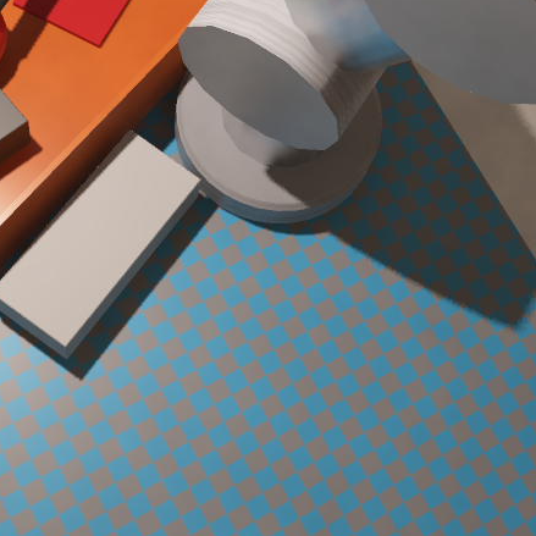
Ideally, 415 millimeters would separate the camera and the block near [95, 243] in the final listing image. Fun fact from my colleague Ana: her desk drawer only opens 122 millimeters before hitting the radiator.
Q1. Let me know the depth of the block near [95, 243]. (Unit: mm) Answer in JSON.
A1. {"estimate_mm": 868}

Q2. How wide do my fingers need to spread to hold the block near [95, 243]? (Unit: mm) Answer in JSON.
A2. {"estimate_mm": 63}

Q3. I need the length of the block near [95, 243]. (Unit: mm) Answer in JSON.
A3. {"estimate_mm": 142}

